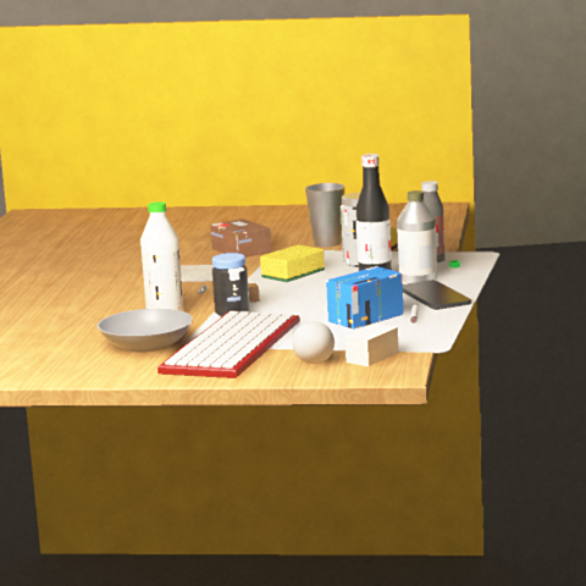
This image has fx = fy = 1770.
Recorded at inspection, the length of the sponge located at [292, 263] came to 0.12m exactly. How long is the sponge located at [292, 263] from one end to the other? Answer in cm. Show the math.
True size ≈ 12.0 cm (your figure)
Answer: 12.0 cm
